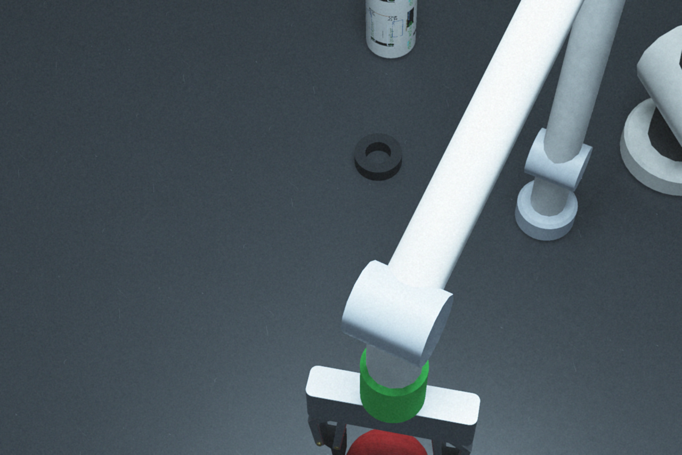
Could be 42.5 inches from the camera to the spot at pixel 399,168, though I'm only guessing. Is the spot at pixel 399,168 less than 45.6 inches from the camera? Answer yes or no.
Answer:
no
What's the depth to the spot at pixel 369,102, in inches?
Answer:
56.2
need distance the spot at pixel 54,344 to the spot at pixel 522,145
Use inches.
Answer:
24.3
